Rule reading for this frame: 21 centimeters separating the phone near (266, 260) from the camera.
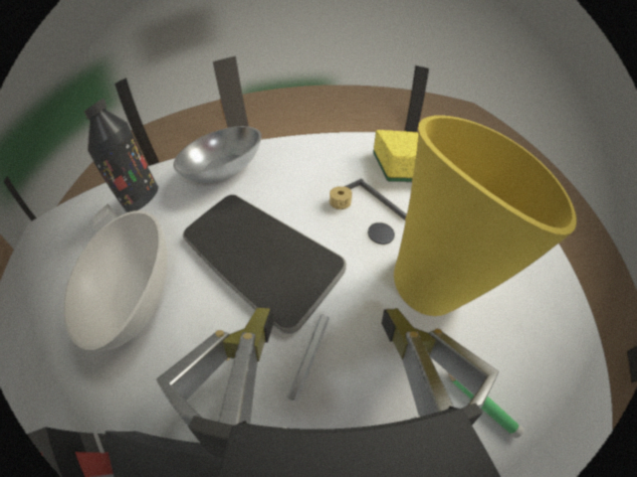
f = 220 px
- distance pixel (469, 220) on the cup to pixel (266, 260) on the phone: 17.7 centimeters
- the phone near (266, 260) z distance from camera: 21 centimeters
